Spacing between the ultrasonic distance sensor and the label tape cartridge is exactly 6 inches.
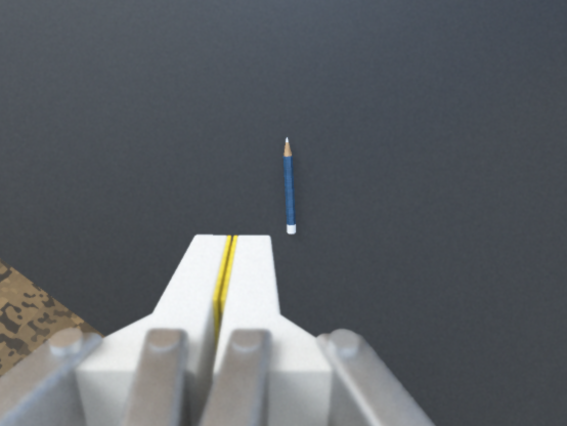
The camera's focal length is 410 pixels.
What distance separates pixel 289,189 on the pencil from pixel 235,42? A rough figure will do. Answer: The distance from pixel 289,189 on the pencil to pixel 235,42 is 5 inches.
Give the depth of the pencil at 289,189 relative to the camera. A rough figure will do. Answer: The camera depth at the pencil at 289,189 is 15 inches.
